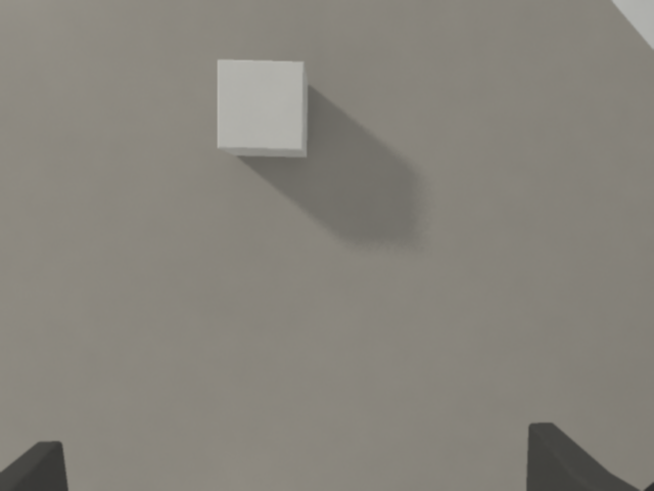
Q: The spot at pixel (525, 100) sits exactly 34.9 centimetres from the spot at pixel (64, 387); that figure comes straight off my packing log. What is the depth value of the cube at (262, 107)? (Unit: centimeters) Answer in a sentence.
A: That's 22.6 centimetres.
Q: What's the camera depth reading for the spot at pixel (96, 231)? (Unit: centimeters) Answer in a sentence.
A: That's 27.8 centimetres.
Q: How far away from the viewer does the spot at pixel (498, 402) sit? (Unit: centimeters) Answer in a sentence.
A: The camera is 29.2 centimetres from the spot at pixel (498, 402).
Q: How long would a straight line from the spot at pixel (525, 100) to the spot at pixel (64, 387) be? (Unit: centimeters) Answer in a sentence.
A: It comes to 34.9 centimetres.
